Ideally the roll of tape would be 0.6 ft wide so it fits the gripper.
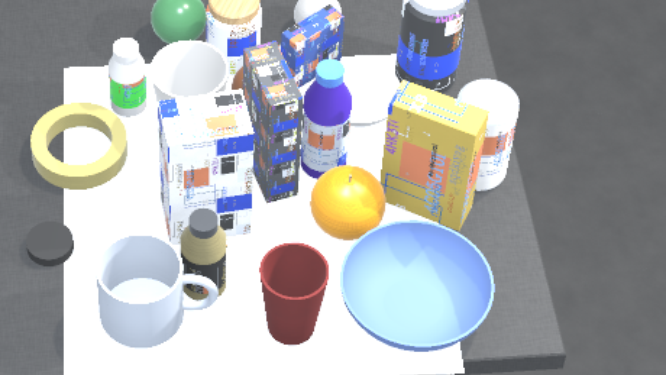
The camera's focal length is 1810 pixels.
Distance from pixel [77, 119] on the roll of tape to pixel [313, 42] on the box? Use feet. About 0.9 ft.
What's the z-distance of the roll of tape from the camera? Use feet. About 6.8 ft.
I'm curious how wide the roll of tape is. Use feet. About 0.4 ft.
